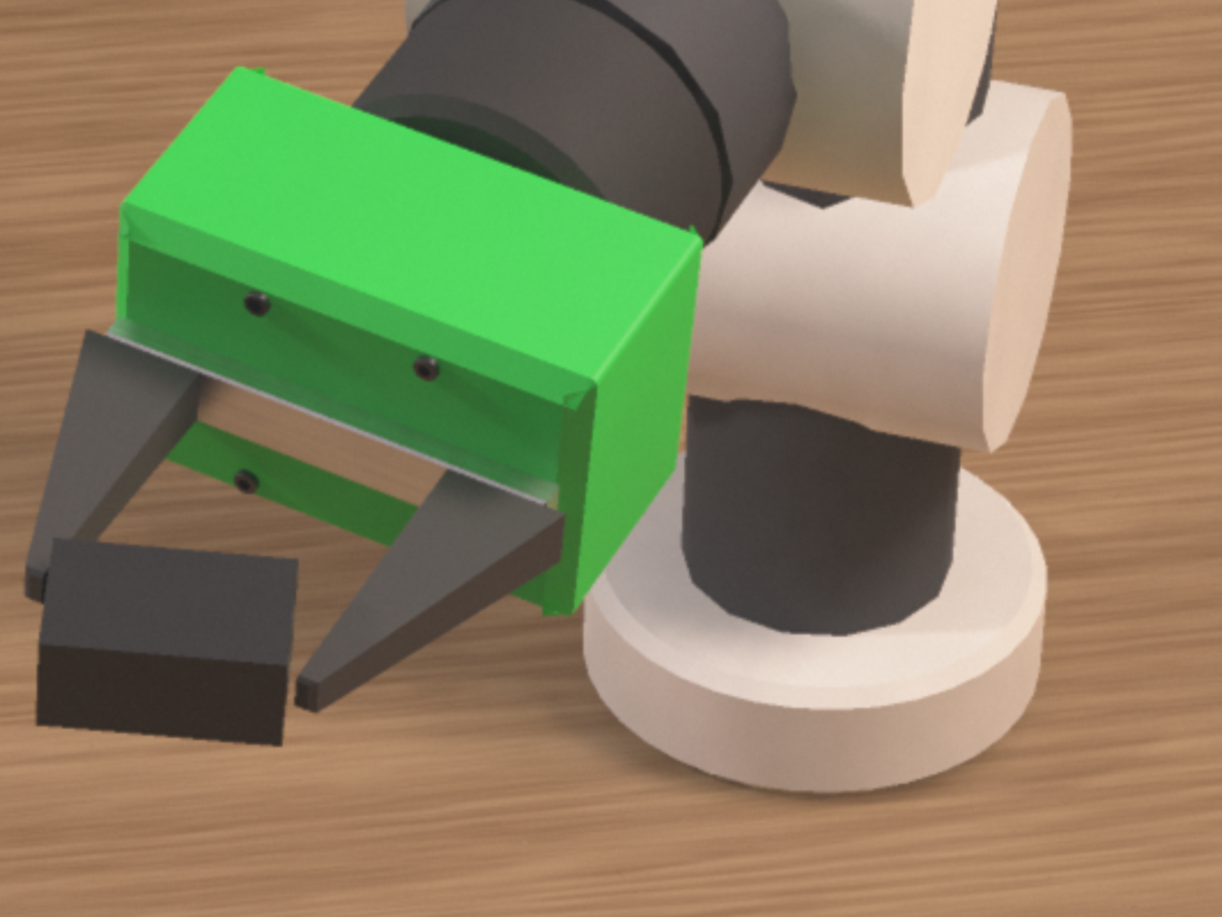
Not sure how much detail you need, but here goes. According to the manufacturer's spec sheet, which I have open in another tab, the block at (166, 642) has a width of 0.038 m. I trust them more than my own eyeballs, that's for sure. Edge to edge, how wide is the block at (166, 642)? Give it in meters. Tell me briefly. 0.038 m
